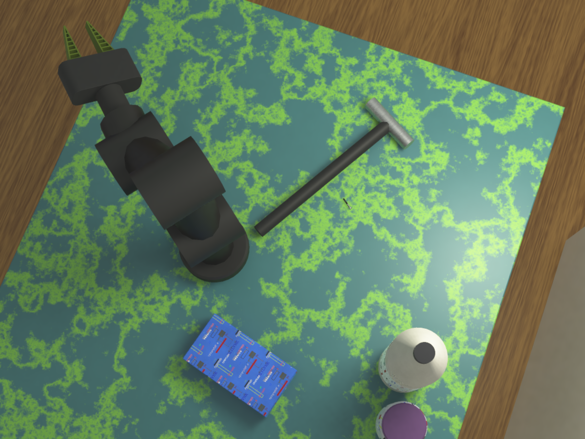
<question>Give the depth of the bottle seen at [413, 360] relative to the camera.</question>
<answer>About 4.1 feet.</answer>
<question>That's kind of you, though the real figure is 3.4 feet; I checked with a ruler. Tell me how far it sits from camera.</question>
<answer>3.4 feet.</answer>
